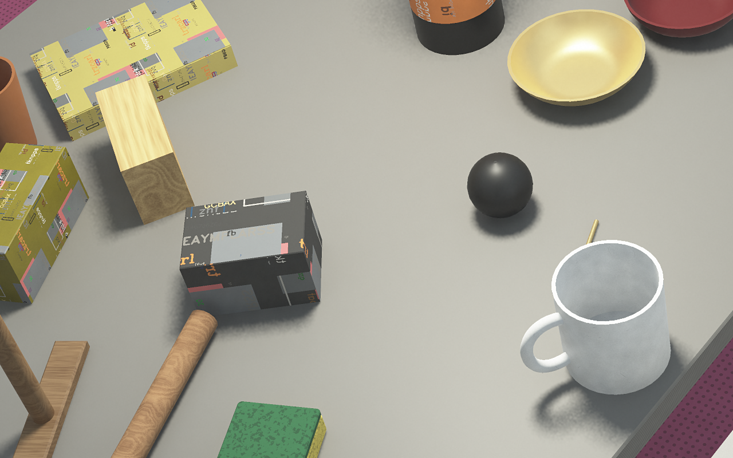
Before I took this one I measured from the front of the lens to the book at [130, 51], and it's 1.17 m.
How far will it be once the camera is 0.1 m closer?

1.07 m

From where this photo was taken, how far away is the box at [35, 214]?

~1.04 m

